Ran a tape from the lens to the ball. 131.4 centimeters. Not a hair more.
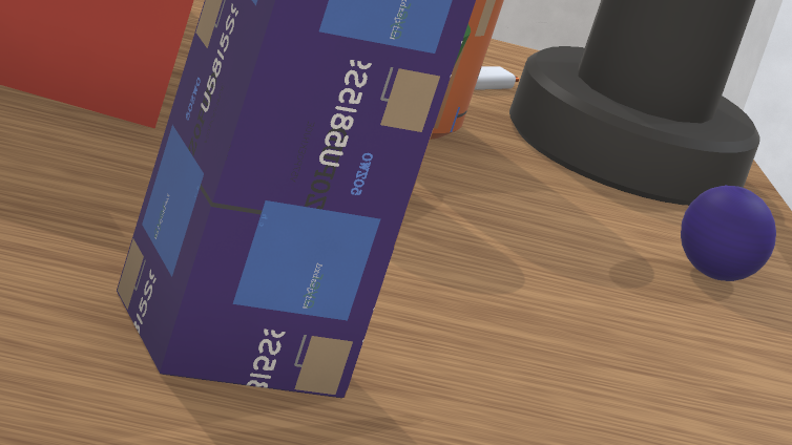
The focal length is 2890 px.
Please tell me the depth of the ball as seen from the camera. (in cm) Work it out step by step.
Depth ≈ 131.4 cm (as stated)
There's nothing to calculate: the depth is 131.4 cm.
